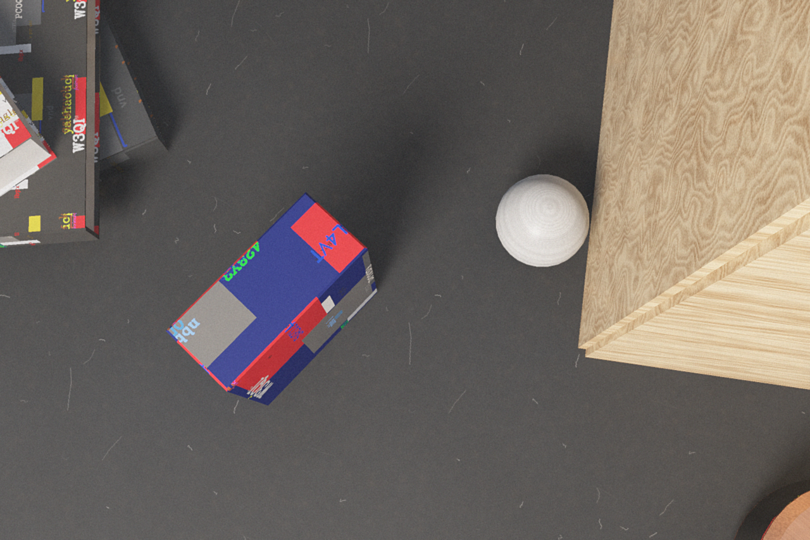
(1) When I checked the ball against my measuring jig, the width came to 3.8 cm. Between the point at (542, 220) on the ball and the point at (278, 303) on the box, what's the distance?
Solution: 11.6 cm.
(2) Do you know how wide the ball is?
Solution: 3.8 cm.
